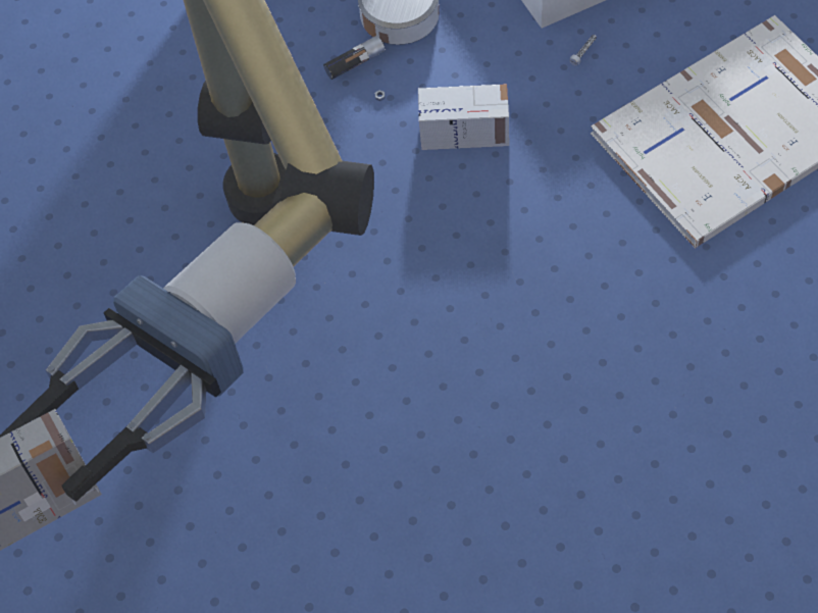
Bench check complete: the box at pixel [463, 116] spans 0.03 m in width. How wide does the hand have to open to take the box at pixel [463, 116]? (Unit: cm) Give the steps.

True size = 3.0 cm (from the question)
Answer: 3.0 cm
